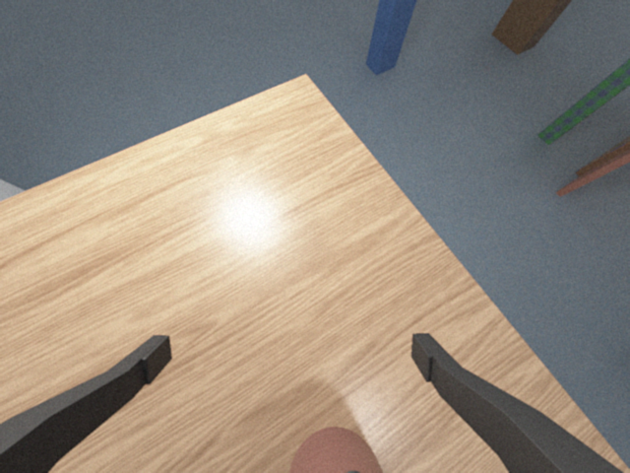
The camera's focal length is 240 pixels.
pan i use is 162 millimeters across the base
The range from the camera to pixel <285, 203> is 313 millimeters.
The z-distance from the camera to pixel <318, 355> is 254 millimeters.
